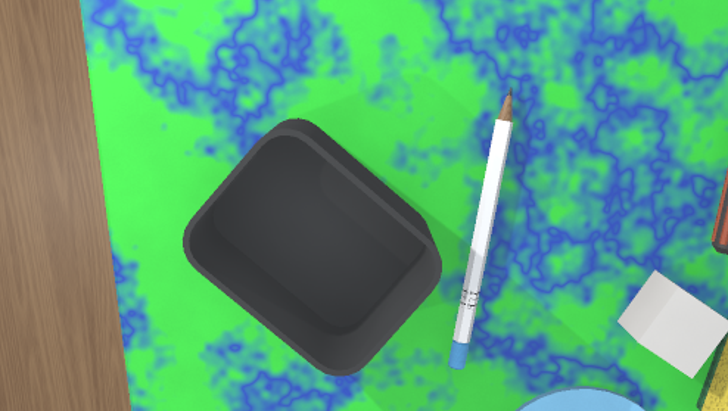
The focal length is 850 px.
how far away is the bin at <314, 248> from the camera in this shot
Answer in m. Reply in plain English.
The depth of the bin at <314, 248> is 0.428 m.

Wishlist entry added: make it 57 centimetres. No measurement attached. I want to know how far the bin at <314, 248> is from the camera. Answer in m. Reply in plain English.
The distance between the lens and the bin at <314, 248> is 0.428 m.

